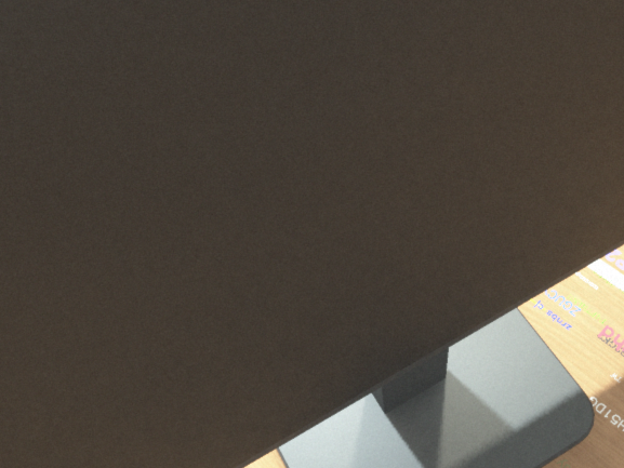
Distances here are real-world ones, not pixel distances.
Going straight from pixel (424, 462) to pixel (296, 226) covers 31.1 centimeters.
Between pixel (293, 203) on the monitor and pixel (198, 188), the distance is 4.3 centimeters.
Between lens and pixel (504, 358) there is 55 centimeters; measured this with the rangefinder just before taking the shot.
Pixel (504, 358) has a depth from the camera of 55 centimeters.
